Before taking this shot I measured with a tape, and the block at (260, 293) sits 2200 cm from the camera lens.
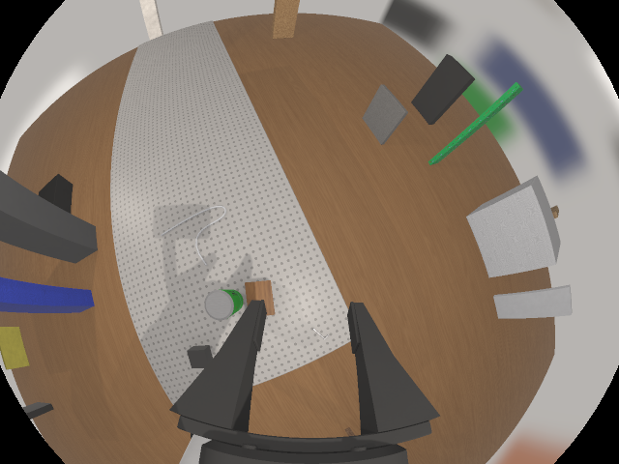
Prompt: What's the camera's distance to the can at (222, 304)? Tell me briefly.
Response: Looks like 31.5 cm.

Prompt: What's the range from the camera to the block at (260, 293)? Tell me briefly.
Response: Roughly 40.8 cm. The 2200 cm figure must have the wrong number or unit.

